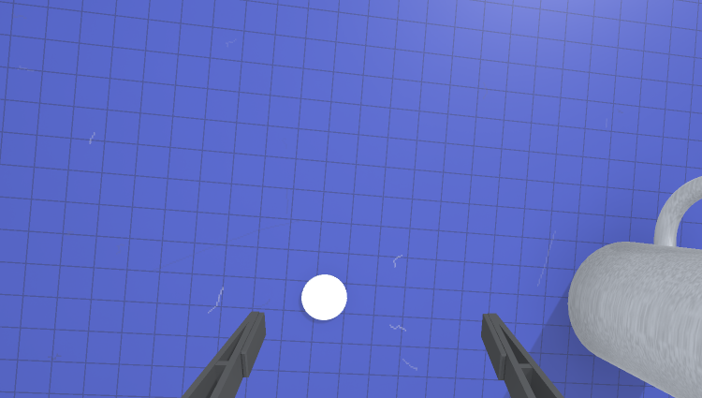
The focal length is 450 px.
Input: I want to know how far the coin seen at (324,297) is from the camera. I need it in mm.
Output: Depth: 238 mm.
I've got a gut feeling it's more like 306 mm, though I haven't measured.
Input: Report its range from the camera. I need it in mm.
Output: It's about 238 mm away.
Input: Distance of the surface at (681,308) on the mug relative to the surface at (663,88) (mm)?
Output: They're about 143 mm apart.
